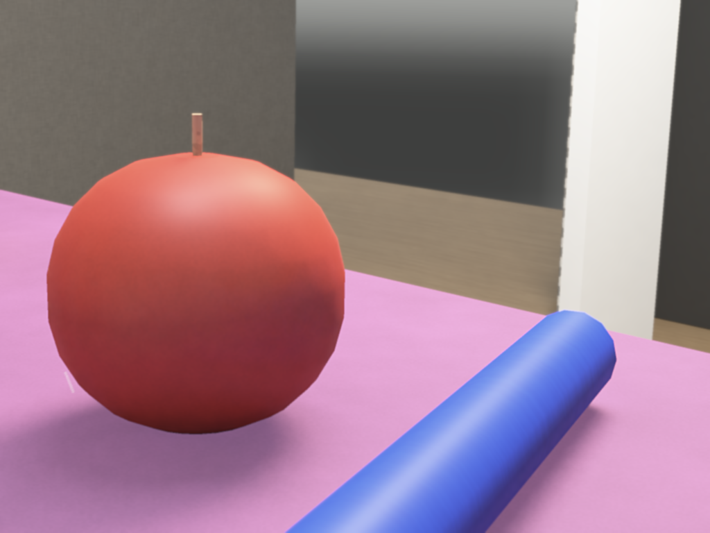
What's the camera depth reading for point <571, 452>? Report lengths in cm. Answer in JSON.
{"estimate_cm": 27.9}
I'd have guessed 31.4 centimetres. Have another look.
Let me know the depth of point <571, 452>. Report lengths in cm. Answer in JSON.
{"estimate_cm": 27.9}
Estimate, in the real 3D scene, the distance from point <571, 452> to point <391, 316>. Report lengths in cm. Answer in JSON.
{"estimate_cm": 12.9}
